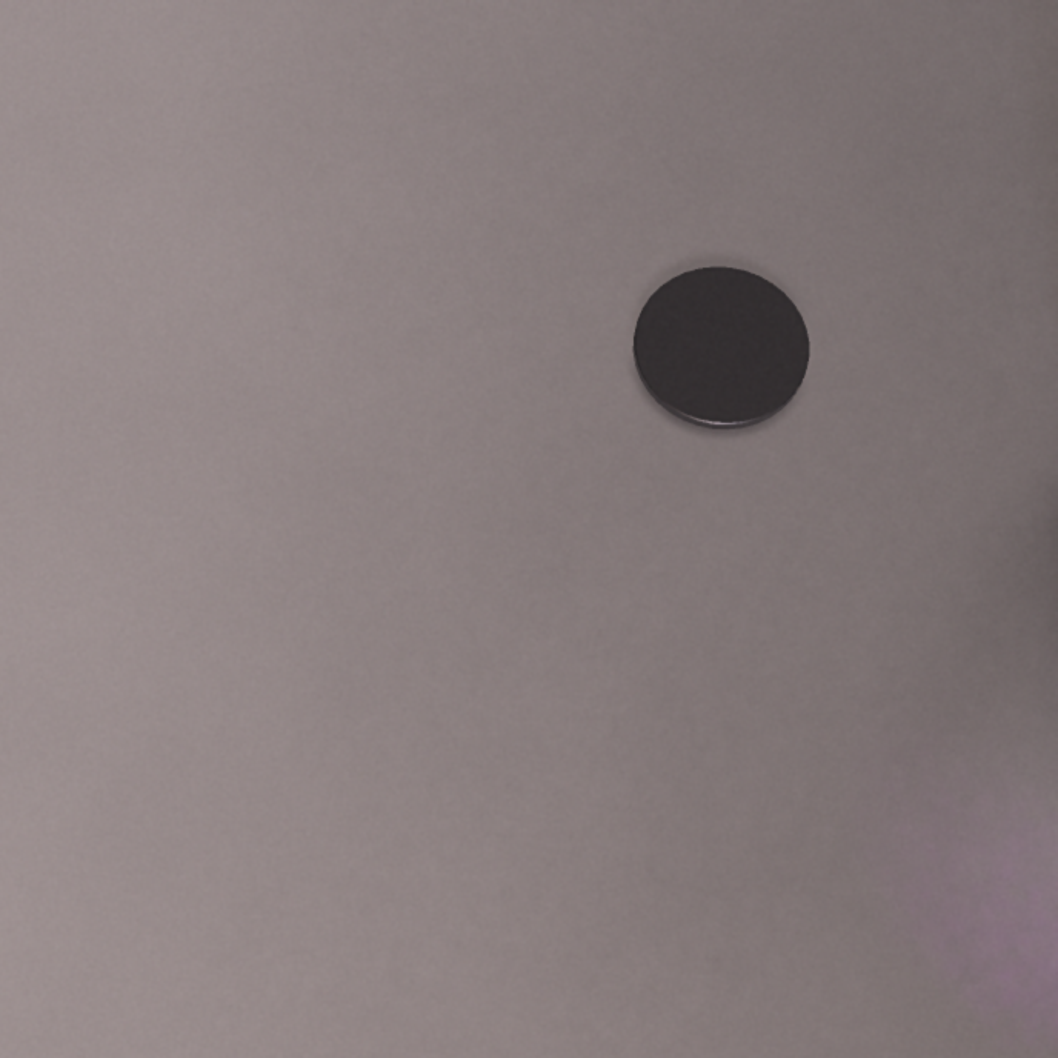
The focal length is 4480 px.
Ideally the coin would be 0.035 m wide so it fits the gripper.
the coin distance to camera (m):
0.642
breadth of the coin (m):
0.025
